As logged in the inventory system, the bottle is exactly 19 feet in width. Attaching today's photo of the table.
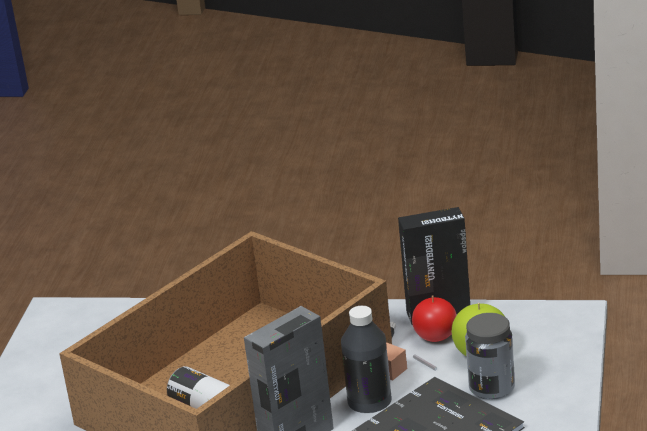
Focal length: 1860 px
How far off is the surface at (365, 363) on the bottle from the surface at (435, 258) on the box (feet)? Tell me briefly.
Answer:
roughly 0.8 feet
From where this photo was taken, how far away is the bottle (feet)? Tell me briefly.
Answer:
8.2 feet or so.
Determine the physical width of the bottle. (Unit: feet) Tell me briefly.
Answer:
About 0.2 feet, going by the photo. Is 19 feet a typo?
